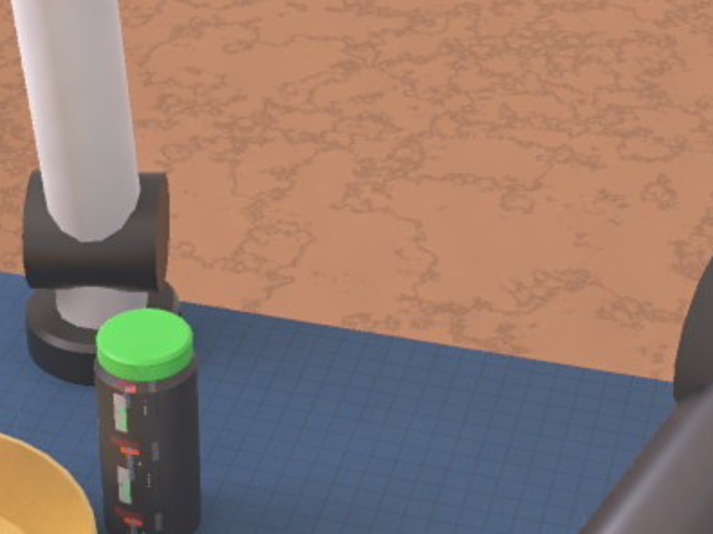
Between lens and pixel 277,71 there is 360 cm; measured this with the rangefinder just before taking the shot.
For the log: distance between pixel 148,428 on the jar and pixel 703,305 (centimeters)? It comes to 50 cm.
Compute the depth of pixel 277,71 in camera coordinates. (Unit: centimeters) Depth: 360 cm.
